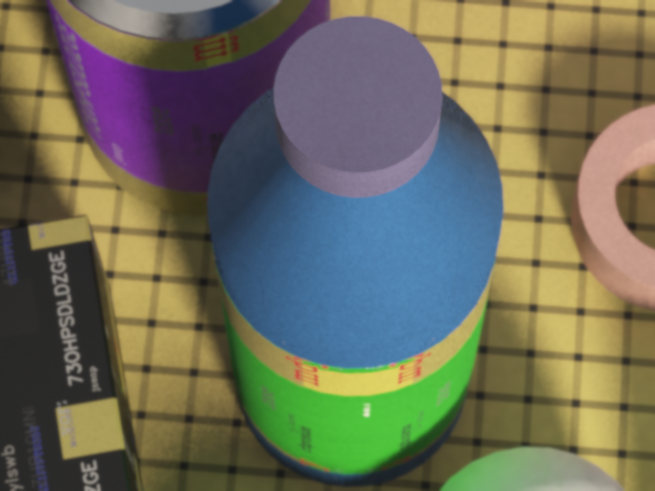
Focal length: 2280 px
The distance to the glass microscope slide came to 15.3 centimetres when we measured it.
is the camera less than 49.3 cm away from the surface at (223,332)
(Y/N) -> N
